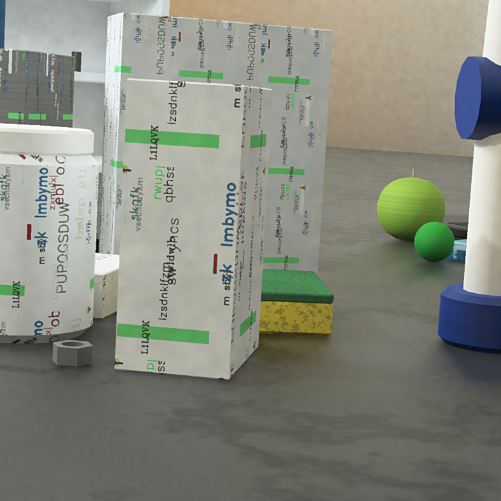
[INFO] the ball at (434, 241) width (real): 39 mm.
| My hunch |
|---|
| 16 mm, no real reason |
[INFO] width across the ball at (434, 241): 39 mm.
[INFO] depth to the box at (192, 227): 612 mm.
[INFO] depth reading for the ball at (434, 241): 1147 mm.
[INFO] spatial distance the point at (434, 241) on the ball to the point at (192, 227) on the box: 567 mm.
